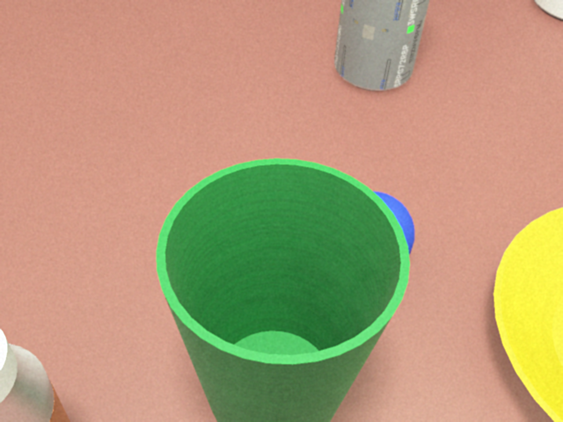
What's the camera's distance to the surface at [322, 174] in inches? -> 10 inches.
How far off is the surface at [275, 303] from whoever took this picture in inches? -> 12.2 inches.
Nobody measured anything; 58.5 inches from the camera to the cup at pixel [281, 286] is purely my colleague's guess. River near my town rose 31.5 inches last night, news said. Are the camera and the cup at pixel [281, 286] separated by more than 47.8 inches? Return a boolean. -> False
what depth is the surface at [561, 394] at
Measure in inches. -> 11.9 inches.
